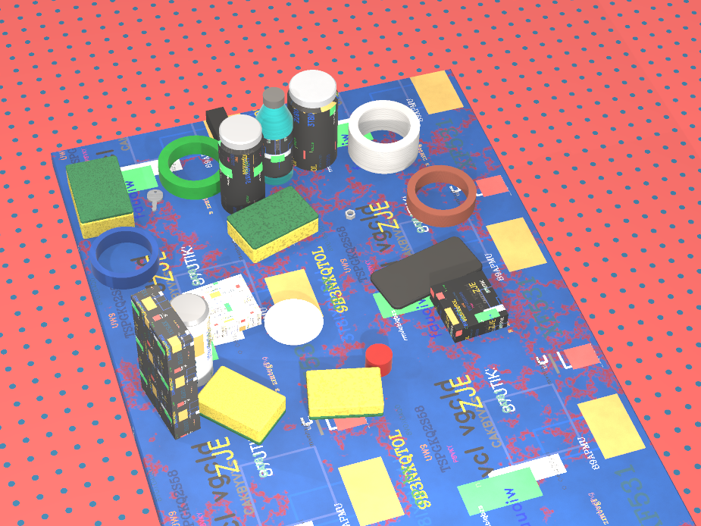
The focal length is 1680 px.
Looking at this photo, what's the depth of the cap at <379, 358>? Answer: 2.16 m
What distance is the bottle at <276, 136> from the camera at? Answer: 2.32 m
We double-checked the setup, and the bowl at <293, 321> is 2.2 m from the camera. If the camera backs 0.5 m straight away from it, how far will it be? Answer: 2.7 m
